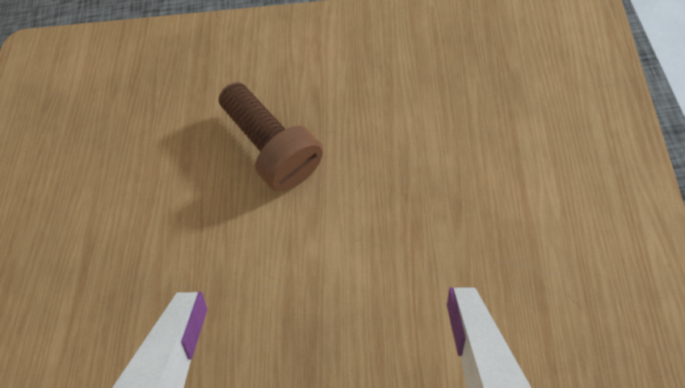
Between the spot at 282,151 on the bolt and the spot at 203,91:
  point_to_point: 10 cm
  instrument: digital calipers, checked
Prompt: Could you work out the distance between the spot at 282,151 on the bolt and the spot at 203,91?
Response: 10 cm

